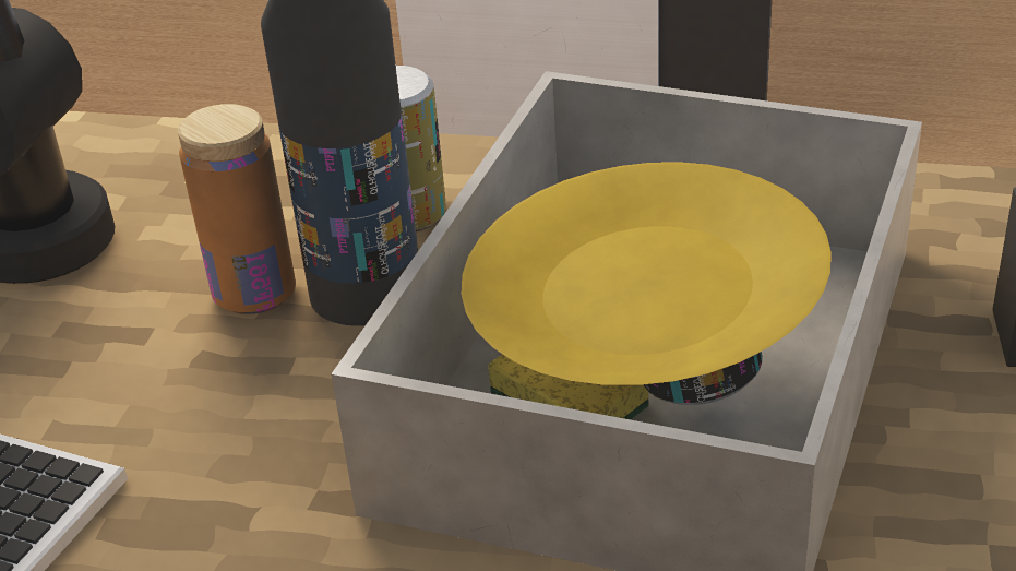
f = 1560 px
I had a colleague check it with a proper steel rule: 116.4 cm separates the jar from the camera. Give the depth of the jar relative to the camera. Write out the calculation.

Depth ~ 116.4 cm (as stated)
Answer: 116.4 cm
